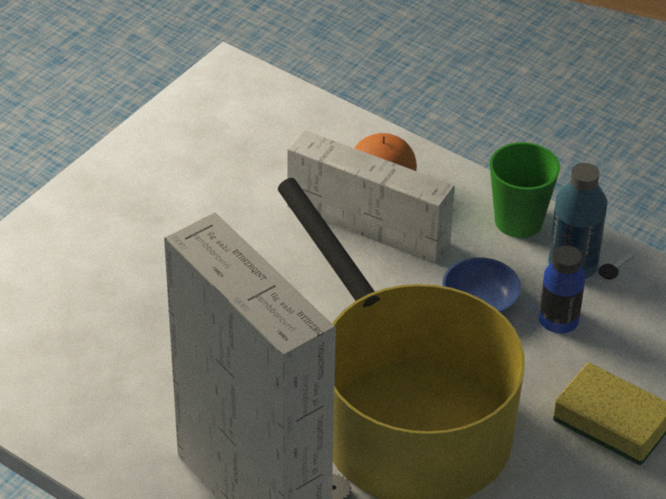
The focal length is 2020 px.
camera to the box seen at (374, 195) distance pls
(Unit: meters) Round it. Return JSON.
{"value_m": 2.2}
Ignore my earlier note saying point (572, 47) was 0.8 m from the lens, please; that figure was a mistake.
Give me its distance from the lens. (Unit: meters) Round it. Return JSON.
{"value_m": 3.7}
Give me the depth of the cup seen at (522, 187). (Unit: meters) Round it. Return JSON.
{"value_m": 2.3}
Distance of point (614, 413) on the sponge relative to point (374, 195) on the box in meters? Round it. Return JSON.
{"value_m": 0.4}
